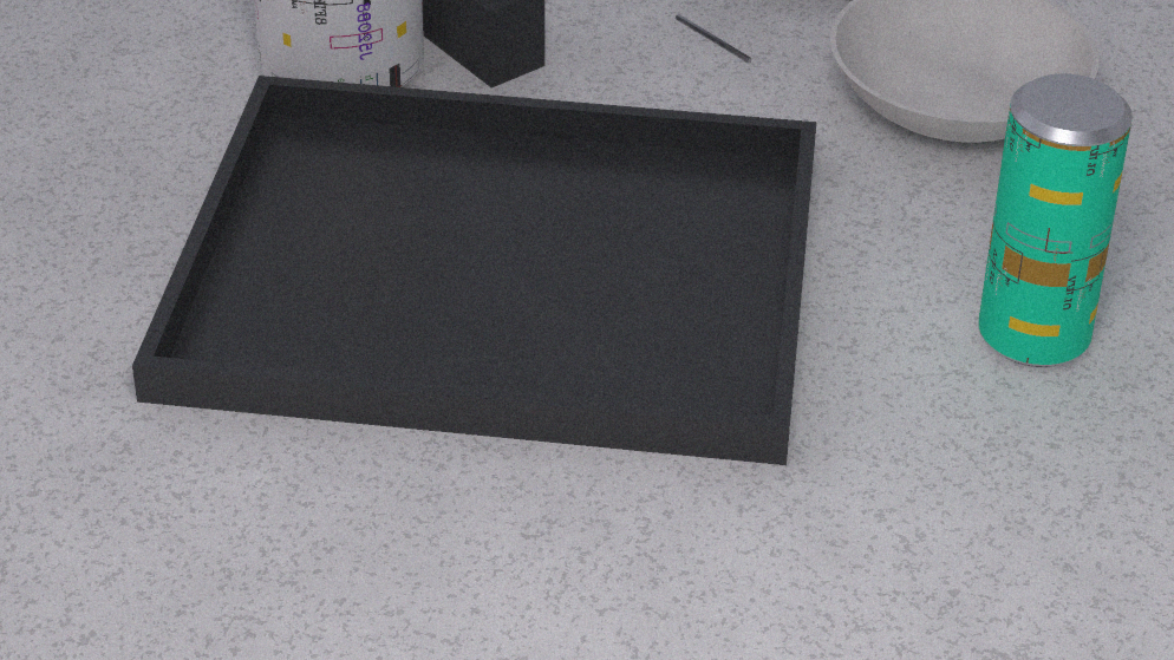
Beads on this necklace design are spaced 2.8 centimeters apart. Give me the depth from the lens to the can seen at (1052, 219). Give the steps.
Physical size ≈ 14.0 cm
Opposite edges: (1028, 365), (1077, 74)
Apparent size = √((1077 - 1028)² + (365 - 74)²) = 295 px
Focal length ≈ 2330 px
Depth = focal length × physical size / apparent size = 2330 × 14.0 / 295 = 110.6 cm
